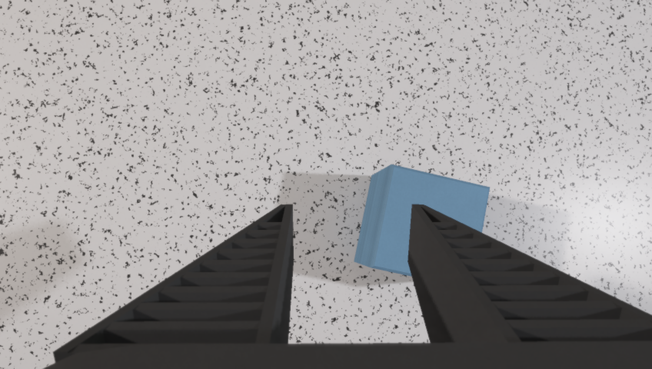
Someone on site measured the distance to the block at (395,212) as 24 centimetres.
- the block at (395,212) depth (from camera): 24 centimetres
